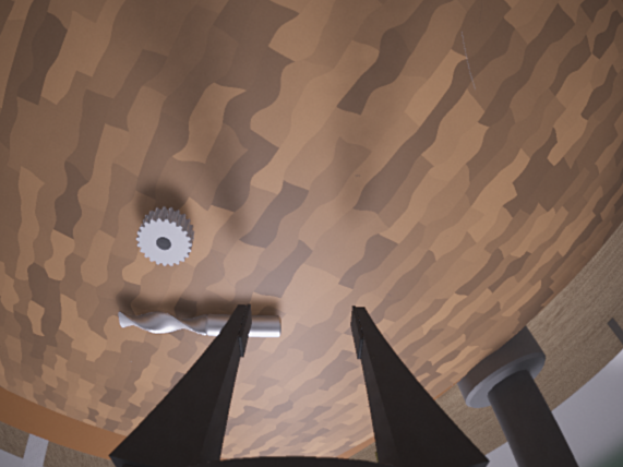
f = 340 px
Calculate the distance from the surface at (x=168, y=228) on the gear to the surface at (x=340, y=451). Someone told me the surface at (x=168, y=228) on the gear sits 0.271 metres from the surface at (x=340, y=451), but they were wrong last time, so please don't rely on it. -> 0.34 metres
